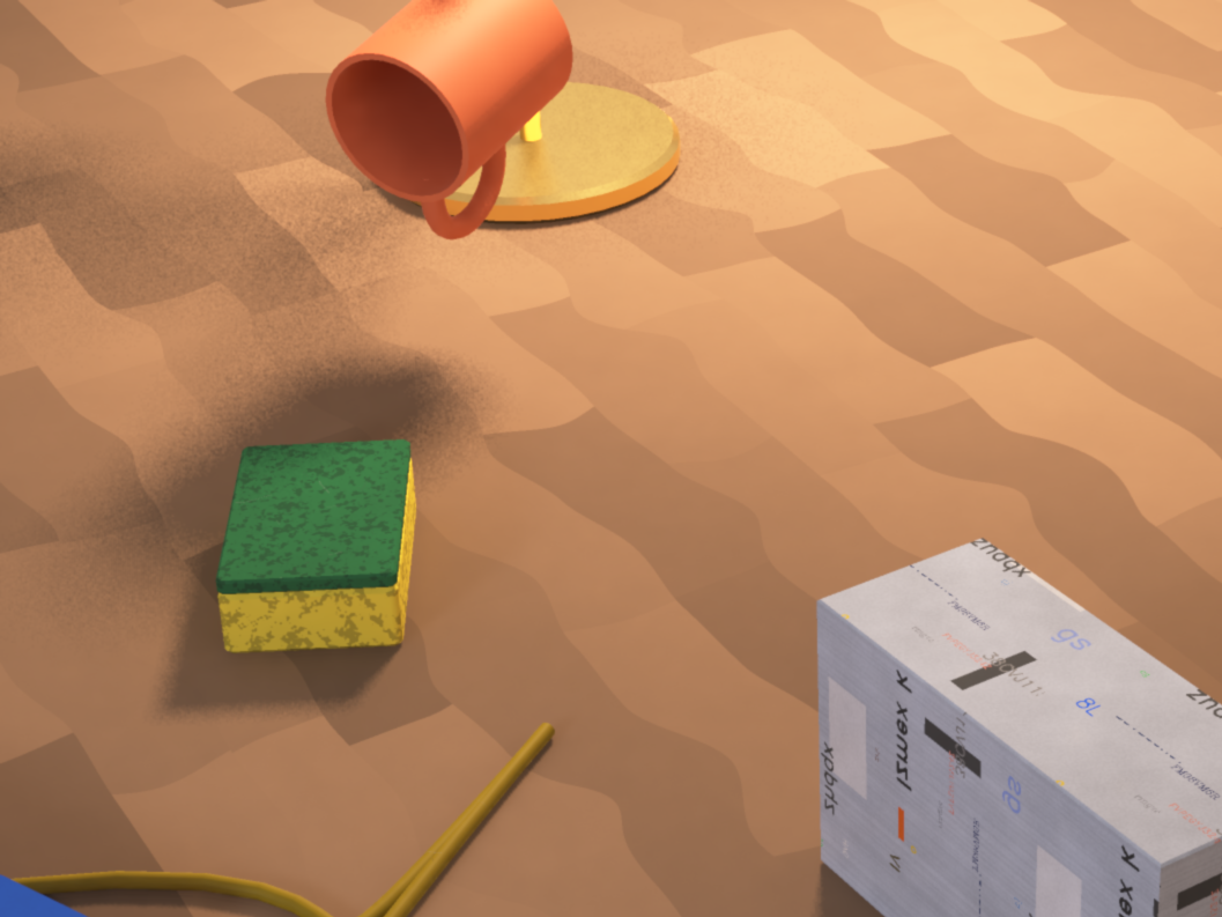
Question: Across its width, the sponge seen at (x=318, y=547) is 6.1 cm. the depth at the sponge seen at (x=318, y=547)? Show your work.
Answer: Real size = 6.1 cm (from the question)
Opposite edges: (222, 550), (412, 542)
Apparent size = √((412 − 222)² + (550 − 542)²) = 190 px
Focal length ≈ 2980 px
Distance = focal length × real size / apparent size = 2980 × 6.1 / 190 = 95.7 cm
